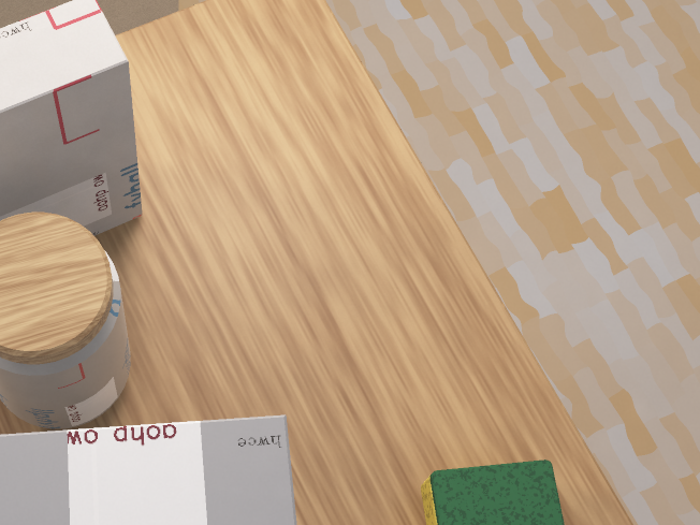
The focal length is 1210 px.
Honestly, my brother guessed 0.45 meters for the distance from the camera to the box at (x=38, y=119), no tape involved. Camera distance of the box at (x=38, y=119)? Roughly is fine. ~0.52 meters.
